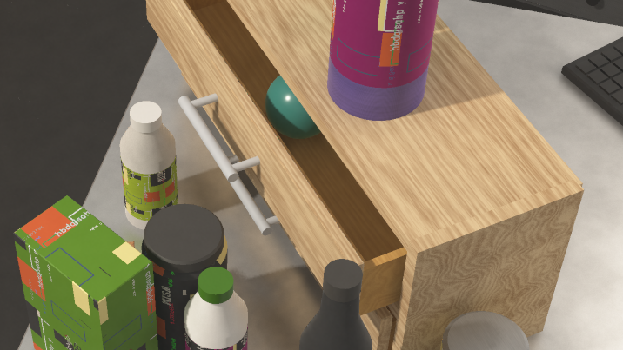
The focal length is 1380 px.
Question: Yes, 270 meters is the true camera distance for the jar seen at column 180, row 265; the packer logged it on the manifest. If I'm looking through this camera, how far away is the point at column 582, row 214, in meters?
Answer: about 1.433 meters

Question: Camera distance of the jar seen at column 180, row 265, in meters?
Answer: About 1.184 meters, going by the photo. Is 270 meters a typo?

